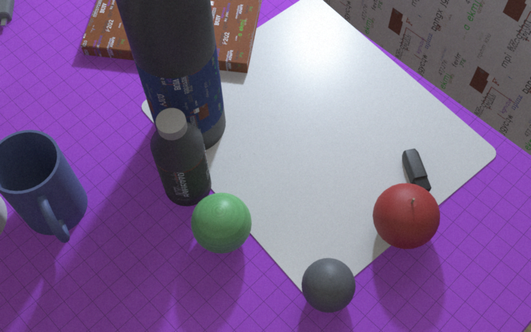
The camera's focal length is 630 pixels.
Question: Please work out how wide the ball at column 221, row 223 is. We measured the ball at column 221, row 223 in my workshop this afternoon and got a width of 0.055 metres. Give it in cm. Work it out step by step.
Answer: Physical span ≈ 5.5 cm (from the question)
There's nothing to calculate: the width is 5.5 cm.
